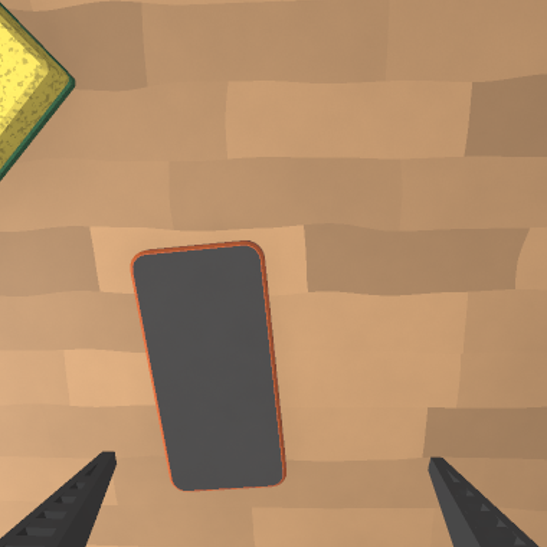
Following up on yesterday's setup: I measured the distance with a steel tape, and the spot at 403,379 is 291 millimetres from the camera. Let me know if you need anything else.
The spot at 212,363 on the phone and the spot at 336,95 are 183 millimetres apart.
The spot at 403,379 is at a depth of 291 millimetres.
